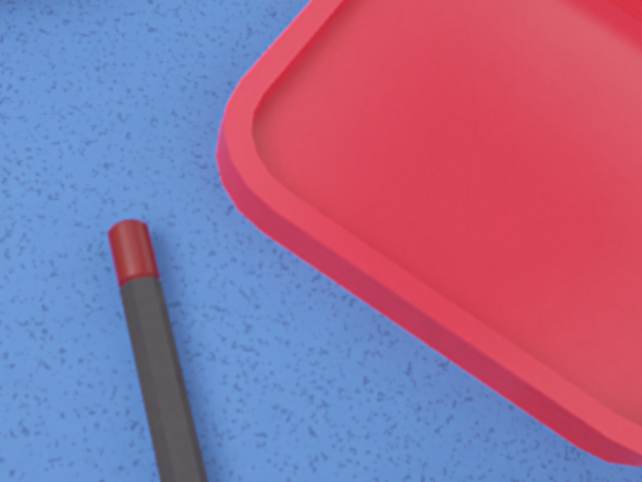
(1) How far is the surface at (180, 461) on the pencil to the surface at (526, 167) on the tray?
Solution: approximately 12 centimetres
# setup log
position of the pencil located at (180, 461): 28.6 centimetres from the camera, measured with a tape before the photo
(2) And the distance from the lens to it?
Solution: 28.6 centimetres
